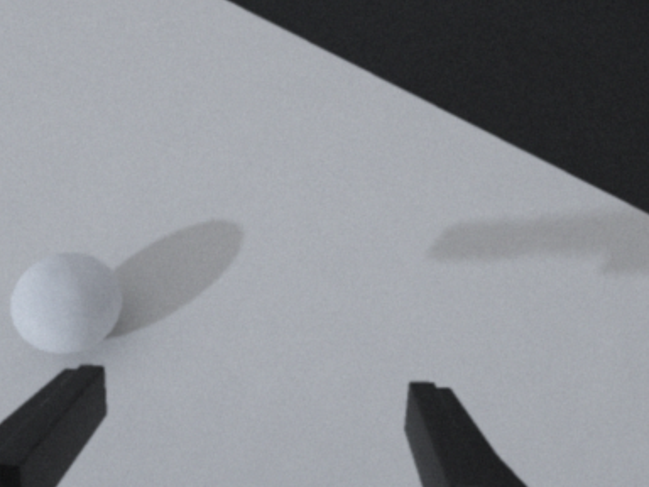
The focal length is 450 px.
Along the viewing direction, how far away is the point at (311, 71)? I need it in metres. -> 0.322 metres
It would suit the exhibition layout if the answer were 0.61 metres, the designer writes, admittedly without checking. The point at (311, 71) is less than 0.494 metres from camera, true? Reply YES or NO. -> YES
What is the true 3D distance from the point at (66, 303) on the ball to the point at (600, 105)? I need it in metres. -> 2 metres
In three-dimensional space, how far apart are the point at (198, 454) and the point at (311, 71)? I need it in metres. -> 0.258 metres
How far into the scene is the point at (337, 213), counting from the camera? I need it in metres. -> 0.245 metres
